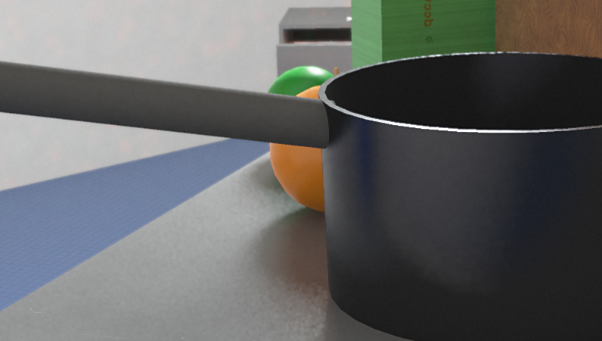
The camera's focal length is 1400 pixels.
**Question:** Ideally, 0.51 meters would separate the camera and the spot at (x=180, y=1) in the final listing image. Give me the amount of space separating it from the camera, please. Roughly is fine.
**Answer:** about 4.22 meters

